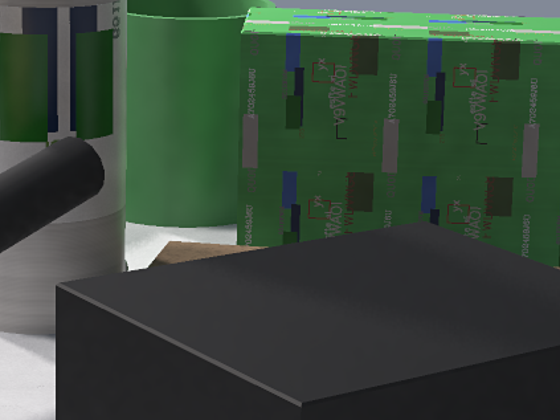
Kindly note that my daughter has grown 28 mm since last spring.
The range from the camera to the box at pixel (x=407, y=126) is 811 mm.
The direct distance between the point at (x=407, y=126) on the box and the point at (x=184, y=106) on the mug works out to 119 mm.
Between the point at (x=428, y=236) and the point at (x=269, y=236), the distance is 142 mm.
